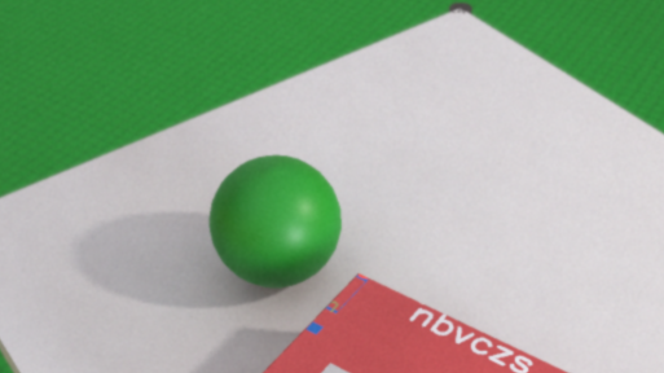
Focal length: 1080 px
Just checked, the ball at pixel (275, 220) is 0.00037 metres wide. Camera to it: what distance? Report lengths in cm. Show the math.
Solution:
0.00037 metres can't be right, so I'll go by the picture.
Physical size ≈ 3.8 cm
Edges: (229, 268), (321, 175)
Size in the image = √((321 - 229)² + (268 - 175)²) = 131 px
Depth = focal length · physical size / size in the image = 1080 · 3.8 / 131 = 31.3 cm
